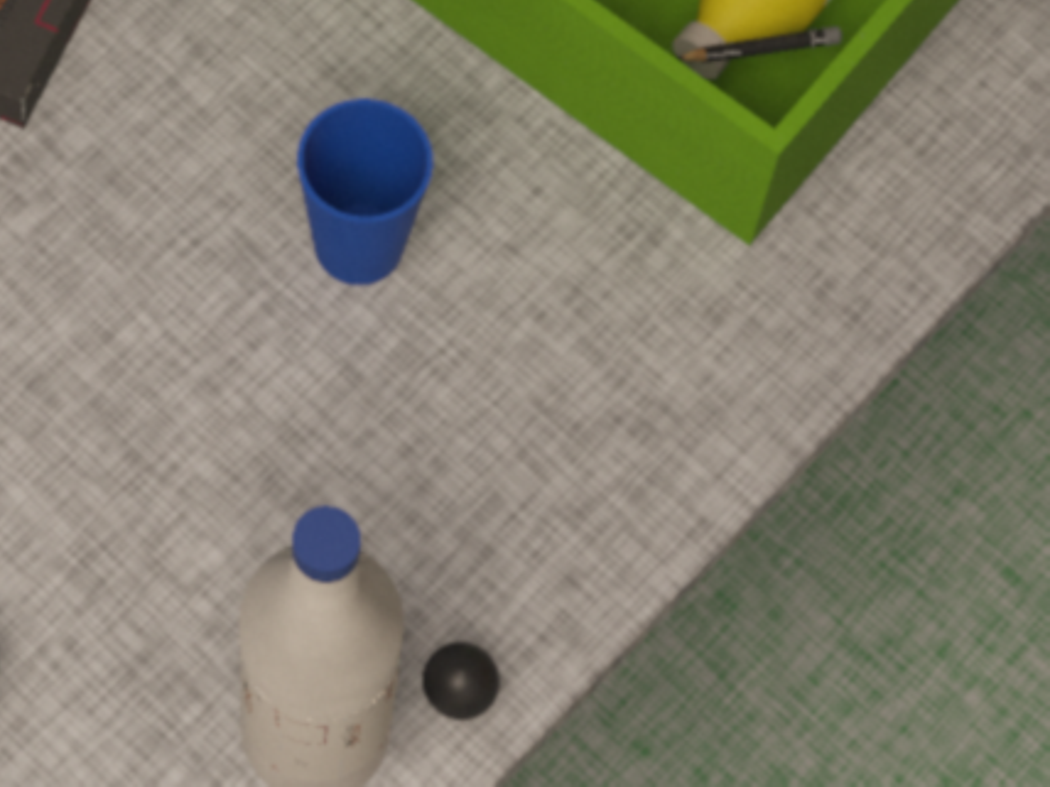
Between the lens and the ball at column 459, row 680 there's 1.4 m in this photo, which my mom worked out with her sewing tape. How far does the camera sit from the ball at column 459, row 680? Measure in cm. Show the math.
Depth = 140.0 cm, as given
Answer: 140.0 cm
